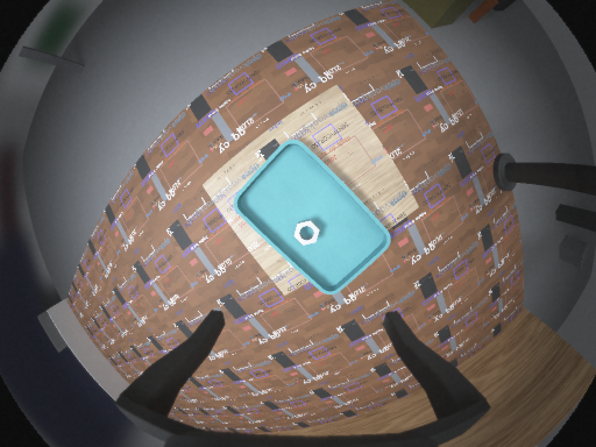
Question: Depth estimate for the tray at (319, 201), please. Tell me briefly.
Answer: The camera is 35.8 centimetres from the tray at (319, 201).

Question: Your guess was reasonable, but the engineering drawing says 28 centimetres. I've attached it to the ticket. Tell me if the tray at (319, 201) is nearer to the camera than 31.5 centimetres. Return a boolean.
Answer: True

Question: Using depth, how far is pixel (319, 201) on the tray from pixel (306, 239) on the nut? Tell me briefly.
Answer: I get 5.3 centimetres.

